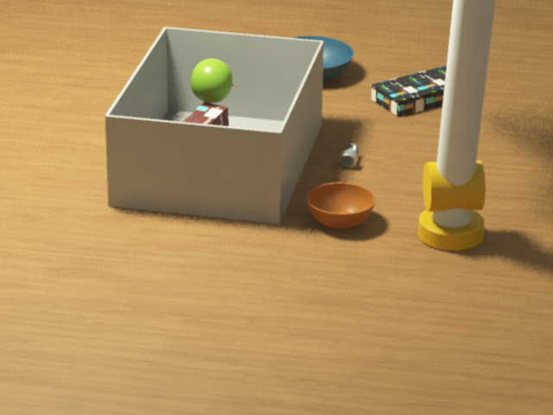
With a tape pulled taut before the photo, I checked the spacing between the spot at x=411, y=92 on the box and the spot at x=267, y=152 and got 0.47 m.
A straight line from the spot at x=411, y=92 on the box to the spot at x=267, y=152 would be 0.47 m long.
